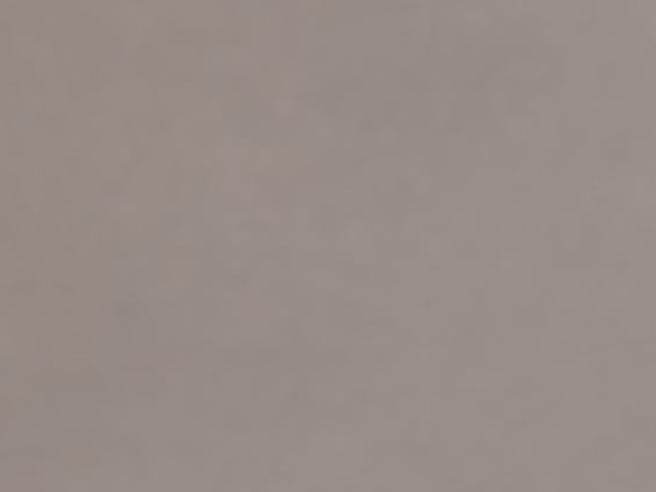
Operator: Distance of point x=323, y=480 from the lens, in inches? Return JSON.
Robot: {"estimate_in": 37.1}
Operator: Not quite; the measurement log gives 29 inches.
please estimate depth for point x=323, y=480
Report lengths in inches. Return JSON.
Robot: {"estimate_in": 29}
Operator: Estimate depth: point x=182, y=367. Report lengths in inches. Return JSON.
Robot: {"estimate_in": 27.3}
